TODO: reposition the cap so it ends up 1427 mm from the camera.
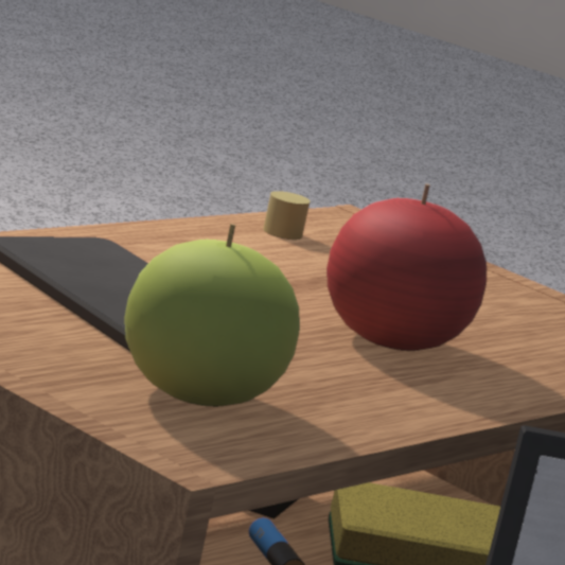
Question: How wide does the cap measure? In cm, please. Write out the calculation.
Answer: Depth ≈ 125.3 cm
Edges: (267, 211), (306, 219)
Apparent size = √((306 − 267)² + (219 − 211)²) = 40 px
Focal length ≈ 2190 px
Real size = depth × apparent size ÷ focal length = 125.3 × 40 ÷ 2190 = 2.3 cm
